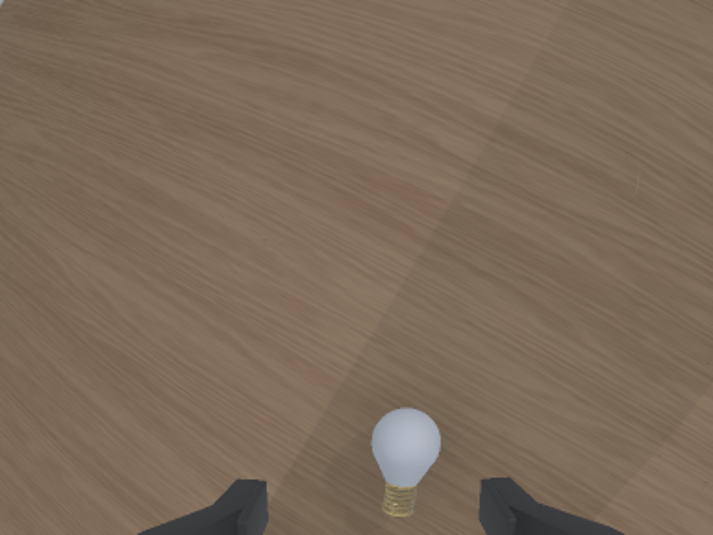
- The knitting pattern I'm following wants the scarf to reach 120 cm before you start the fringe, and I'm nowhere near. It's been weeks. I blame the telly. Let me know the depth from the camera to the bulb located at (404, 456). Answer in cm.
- 19.8 cm
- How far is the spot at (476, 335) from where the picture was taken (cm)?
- 22 cm
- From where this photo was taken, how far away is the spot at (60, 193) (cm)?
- 29.7 cm
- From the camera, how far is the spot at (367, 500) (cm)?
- 23 cm
